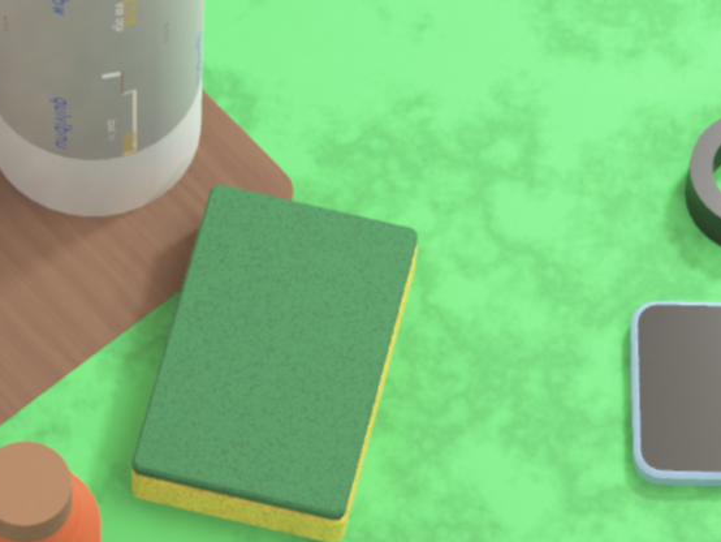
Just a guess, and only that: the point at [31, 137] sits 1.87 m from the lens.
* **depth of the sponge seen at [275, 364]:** 1.74 m
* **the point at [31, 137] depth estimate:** 1.76 m
